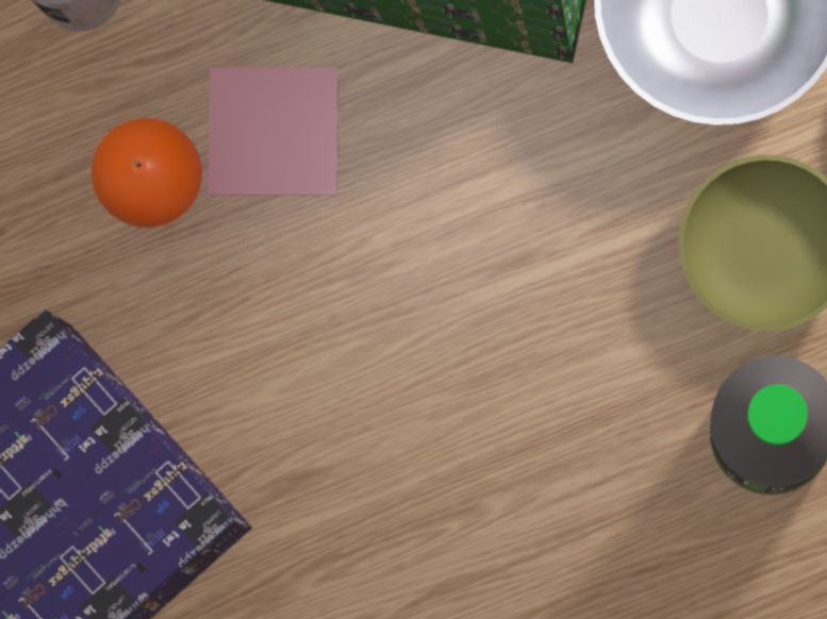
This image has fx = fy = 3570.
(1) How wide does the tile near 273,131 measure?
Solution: Roughly 0.07m
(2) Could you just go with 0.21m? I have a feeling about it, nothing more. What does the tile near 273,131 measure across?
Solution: Roughly 0.07m
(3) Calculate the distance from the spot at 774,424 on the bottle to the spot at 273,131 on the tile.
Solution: Roughly 0.35m
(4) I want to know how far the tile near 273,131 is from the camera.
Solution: Roughly 1.96m
